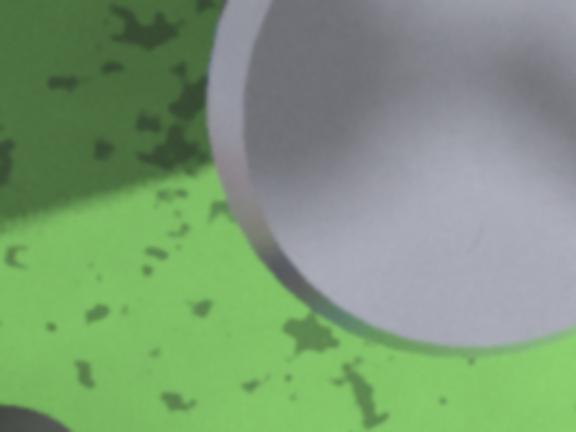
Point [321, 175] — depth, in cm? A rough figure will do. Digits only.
12
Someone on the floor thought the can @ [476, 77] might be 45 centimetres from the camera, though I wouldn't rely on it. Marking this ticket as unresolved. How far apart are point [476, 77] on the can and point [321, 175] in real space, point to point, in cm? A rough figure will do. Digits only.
2
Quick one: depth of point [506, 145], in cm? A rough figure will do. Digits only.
12
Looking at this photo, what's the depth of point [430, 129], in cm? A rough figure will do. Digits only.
12
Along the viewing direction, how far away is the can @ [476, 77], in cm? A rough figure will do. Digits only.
11
